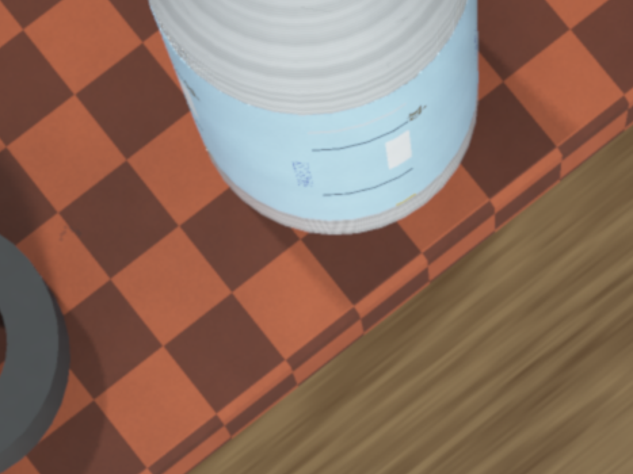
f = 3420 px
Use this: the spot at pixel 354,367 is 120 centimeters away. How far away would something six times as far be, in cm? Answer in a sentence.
That would be 720 centimeters.

